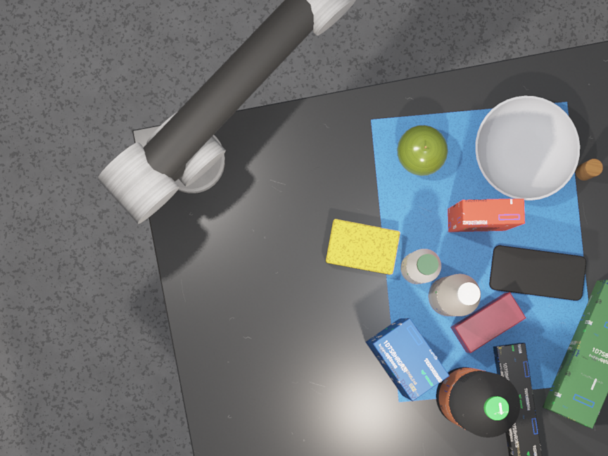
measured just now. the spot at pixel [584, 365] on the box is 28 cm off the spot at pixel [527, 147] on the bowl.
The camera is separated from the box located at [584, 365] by 178 cm.
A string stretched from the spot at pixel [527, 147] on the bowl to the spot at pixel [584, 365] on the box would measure 28 cm.
